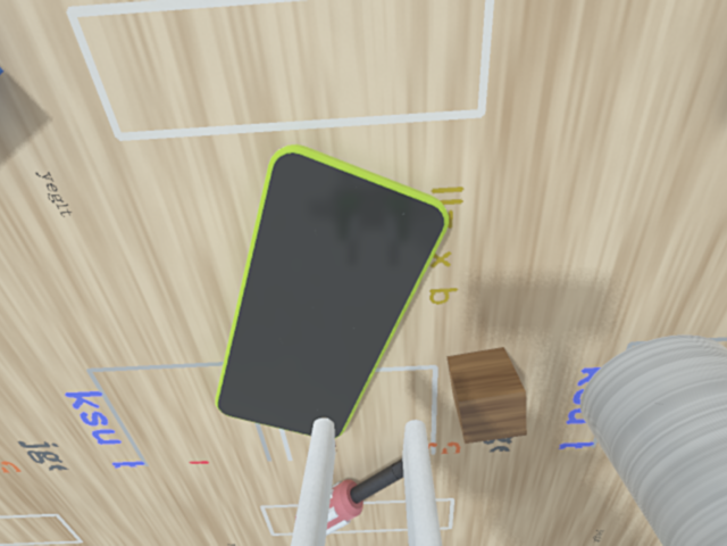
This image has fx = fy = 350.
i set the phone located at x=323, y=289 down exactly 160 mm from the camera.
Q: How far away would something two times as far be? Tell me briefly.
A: It works out to 320 mm.
